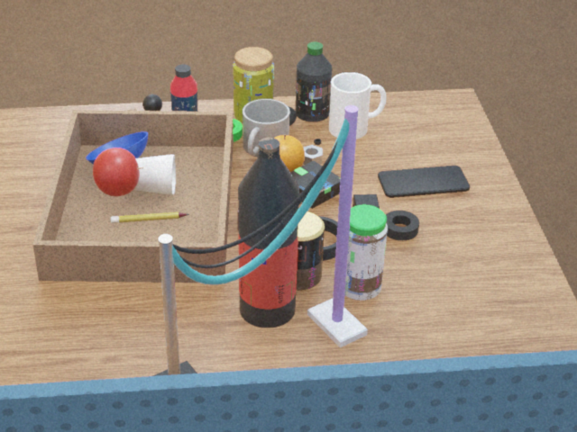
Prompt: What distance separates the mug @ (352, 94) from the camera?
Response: 1.97m

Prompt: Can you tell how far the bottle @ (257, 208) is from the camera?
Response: 1.47m

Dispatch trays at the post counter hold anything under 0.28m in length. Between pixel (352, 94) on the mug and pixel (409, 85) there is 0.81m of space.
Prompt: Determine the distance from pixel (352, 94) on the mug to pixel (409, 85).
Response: 0.81m

